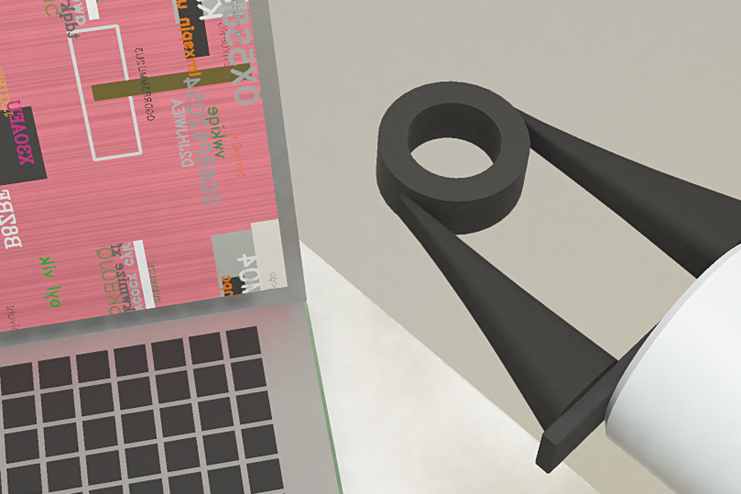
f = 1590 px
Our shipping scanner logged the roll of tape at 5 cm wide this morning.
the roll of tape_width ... 5 cm
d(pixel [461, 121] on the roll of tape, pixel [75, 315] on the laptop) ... 32 cm
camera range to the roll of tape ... 55 cm
